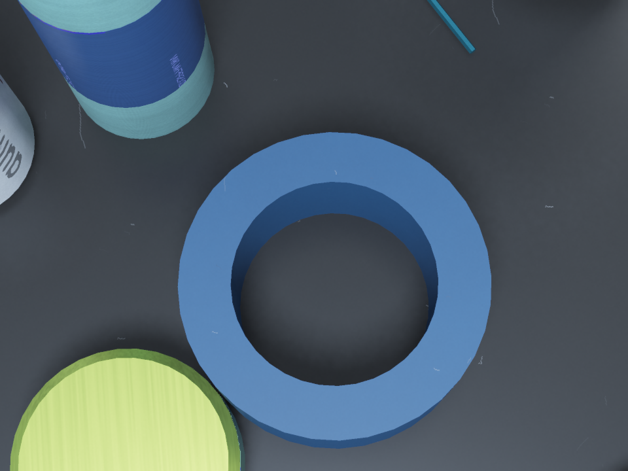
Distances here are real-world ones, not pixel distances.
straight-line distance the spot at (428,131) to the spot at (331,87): 4.5 cm
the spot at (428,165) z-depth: 46.7 cm
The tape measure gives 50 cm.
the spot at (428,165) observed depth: 50 cm
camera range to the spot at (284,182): 49.9 cm
